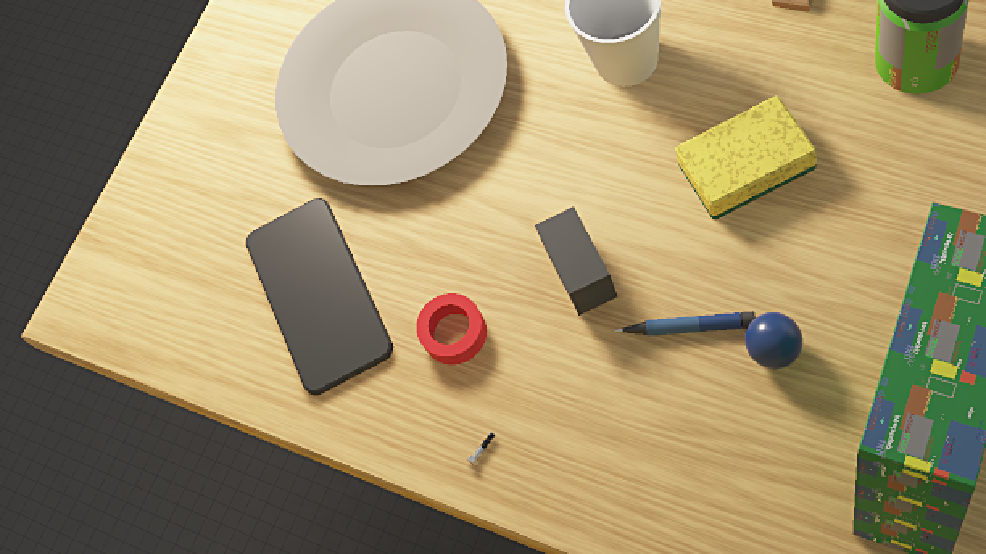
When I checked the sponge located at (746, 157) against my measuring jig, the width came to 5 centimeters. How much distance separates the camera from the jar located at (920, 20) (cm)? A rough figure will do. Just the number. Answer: 75
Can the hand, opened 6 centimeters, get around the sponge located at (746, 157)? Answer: yep
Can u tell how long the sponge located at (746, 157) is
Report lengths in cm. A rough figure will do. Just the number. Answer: 7
